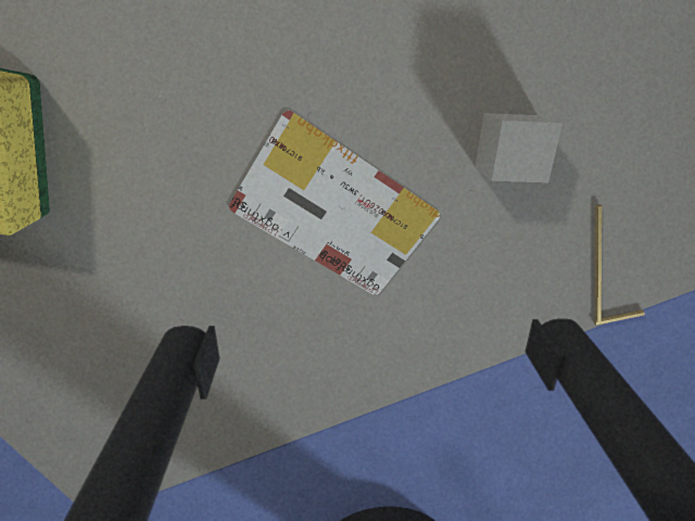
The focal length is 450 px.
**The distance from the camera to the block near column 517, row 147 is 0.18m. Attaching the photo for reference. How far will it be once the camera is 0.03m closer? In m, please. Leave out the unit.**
0.15

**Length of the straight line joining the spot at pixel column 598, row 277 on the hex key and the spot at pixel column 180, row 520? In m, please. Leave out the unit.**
0.31

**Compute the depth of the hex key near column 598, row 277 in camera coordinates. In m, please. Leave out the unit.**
0.23

